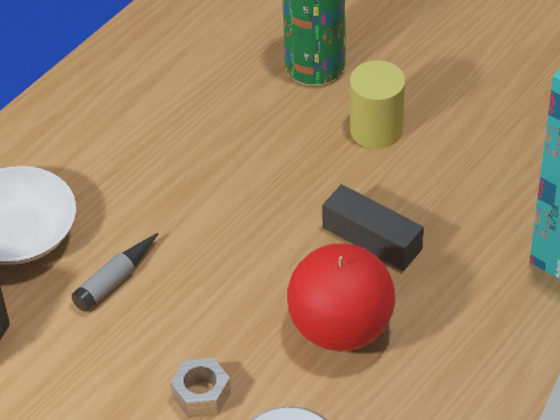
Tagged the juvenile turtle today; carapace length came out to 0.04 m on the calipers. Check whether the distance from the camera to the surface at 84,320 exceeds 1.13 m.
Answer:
Yes.
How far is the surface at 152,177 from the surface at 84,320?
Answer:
Approximately 0.15 m.
